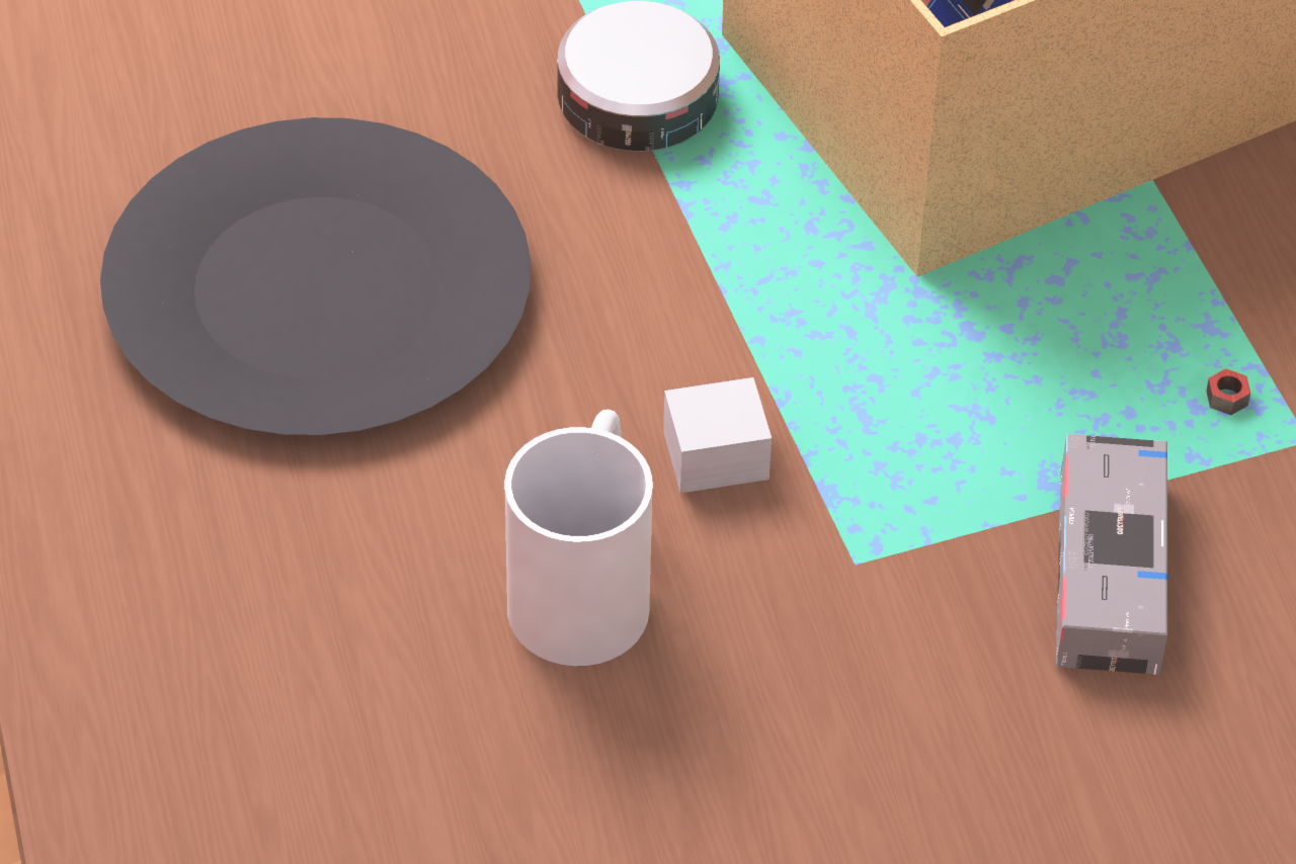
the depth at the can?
2.03 m.
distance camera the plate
1.98 m.
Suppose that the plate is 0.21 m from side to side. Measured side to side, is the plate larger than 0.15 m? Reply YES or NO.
YES.
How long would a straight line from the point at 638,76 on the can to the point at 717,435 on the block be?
0.24 m.
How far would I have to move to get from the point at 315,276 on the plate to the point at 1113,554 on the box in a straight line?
0.42 m.
